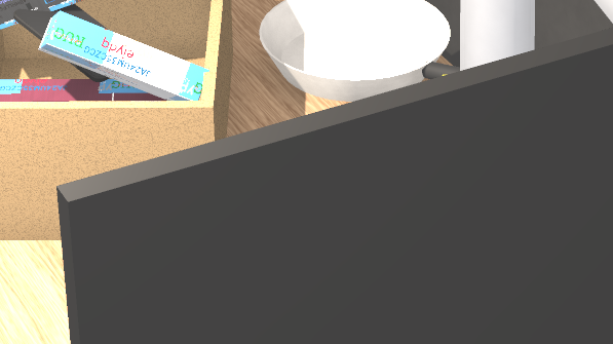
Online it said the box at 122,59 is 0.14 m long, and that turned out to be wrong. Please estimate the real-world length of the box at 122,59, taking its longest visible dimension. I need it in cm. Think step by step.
Depth: about 209.5 cm
Endpoints: (46, 29), (202, 90)
Apparent size = sqrt((202 - 46)^2 + (90 - 29)^2) = 168 px
Focal length: about 1950 px
Actual size = depth * apparent size / focal length = 209.5 * 168 / 1950 = 18.0 cm
